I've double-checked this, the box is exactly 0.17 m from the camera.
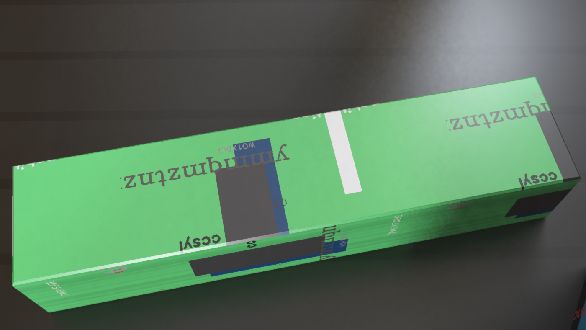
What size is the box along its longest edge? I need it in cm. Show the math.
Depth ≈ 17.0 cm (your figure)
Edges: (12, 242), (566, 147)
Size in the image = √((566 − 12)² + (242 − 147)²) = 562 px
Focal length ≈ 640 px
Physical size = depth × size in the image / focal length = 17.0 × 562 / 640 = 14.9 cm
